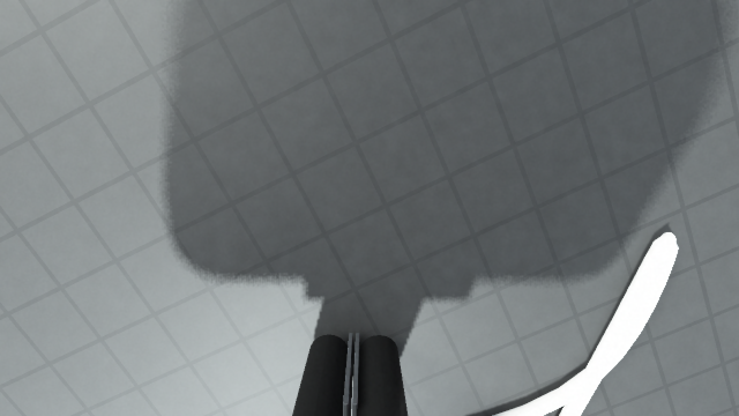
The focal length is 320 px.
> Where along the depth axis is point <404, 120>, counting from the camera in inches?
3.7 inches
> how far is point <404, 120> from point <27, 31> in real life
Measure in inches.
4.1 inches
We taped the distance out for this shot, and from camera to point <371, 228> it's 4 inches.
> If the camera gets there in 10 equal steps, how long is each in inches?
0.4 inches
